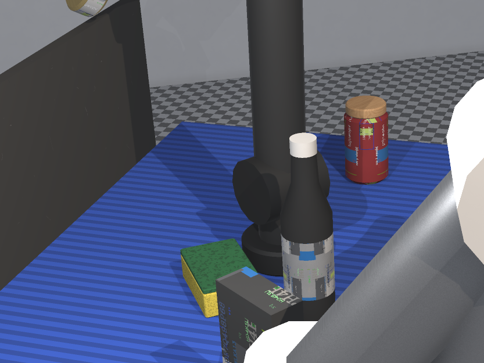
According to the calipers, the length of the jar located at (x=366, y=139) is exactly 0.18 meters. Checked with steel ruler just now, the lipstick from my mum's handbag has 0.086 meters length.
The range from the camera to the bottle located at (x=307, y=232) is 1.67 meters.
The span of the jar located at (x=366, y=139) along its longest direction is 0.18 meters.
